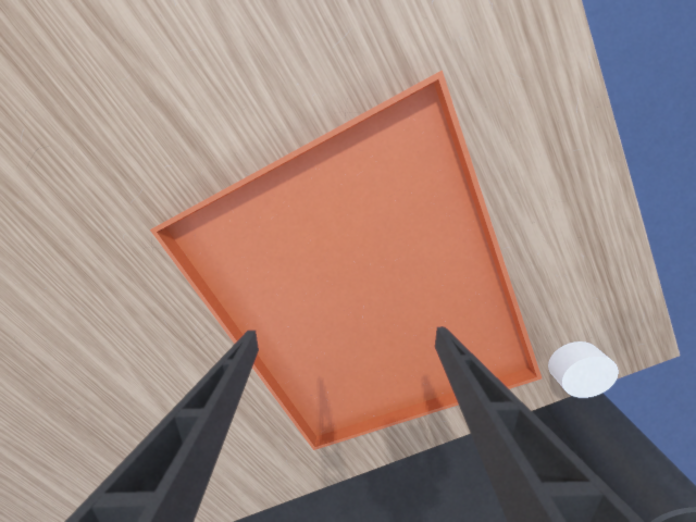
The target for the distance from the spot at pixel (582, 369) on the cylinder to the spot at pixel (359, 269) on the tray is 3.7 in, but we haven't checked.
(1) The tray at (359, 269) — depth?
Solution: 9.5 in
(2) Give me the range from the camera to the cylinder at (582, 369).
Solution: 9.8 in
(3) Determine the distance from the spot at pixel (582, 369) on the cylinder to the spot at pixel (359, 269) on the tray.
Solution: 8.4 in
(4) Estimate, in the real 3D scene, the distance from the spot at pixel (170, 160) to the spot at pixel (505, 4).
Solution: 9.9 in
